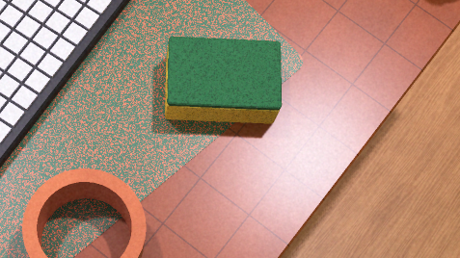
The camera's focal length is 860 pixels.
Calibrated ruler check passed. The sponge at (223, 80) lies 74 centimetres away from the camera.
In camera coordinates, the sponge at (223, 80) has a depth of 74 centimetres.
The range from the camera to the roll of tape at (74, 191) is 71.9 centimetres.
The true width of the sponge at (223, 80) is 9.9 centimetres.
